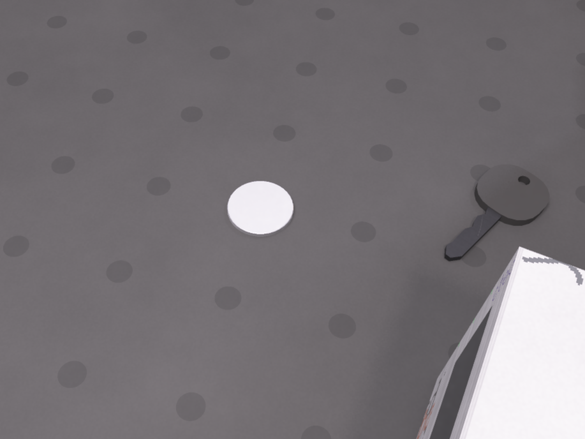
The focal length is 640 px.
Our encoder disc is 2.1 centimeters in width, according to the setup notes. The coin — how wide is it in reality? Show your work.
Depth ≈ 21.1 cm
Edges: (228, 208), (293, 208)
Size in pixels = 293 - 228 = 65 px
Physical size = depth * size in pixels / focal length = 21.1 * 65 / 640 = 2.1 cm
